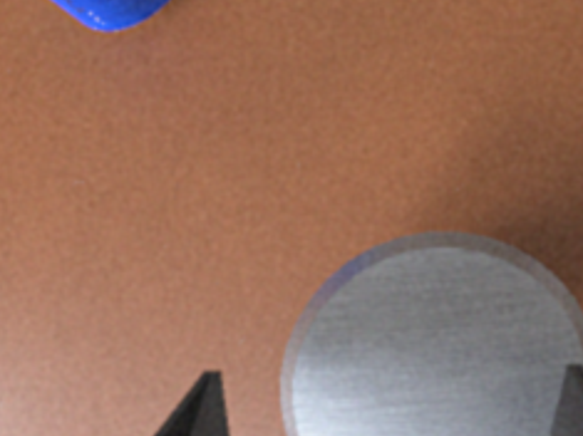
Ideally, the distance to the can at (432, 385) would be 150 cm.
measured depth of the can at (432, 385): 12.5 cm
